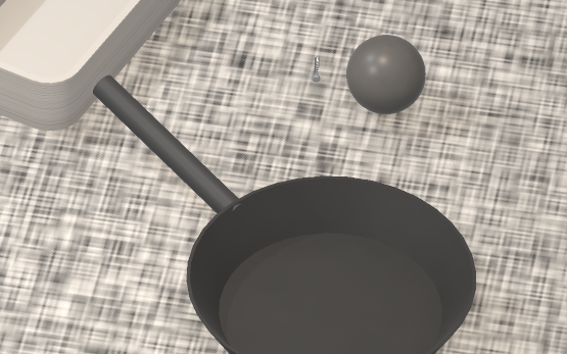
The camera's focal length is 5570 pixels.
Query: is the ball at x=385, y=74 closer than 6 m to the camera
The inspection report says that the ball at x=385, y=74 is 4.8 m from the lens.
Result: Yes.
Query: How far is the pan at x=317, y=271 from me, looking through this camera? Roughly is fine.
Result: 4.7 m.
